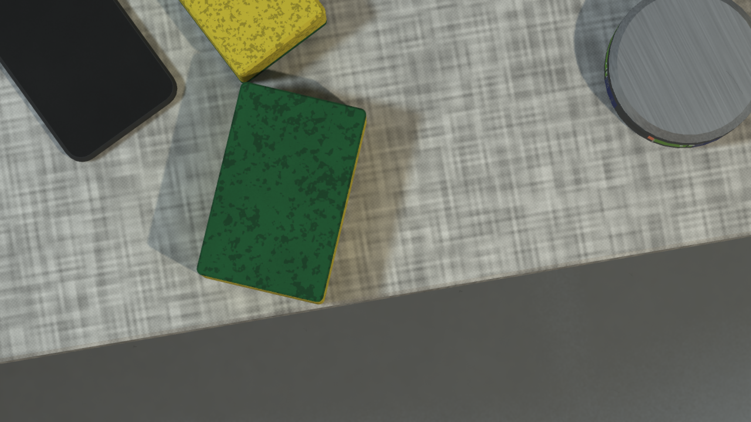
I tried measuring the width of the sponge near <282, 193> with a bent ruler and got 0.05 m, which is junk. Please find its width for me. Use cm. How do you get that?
Distance from the camera: about 122.5 cm
Edges: (218, 177), (346, 208)
Size in the image = sqrt((346 - 218)^2 + (208 - 177)^2) = 132 px
Focal length: about 2310 px
True size = distance from the camera * size in the image / focal length = 122.5 * 132 / 2310 = 7.0 cm
